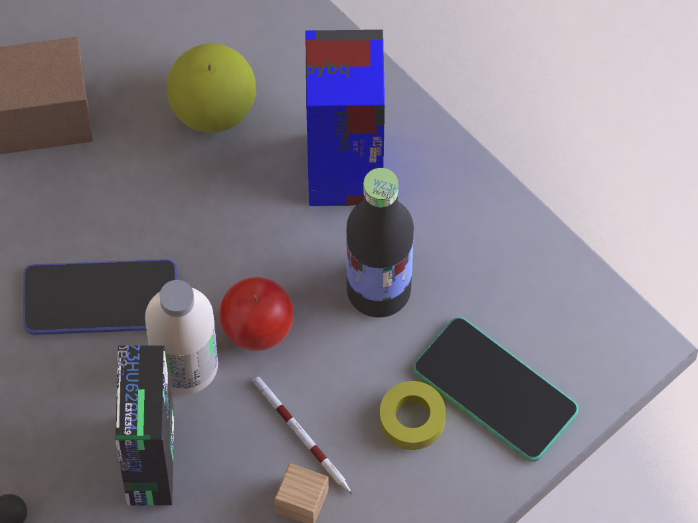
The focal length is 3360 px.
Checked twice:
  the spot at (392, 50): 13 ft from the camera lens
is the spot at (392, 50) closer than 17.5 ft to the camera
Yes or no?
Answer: yes
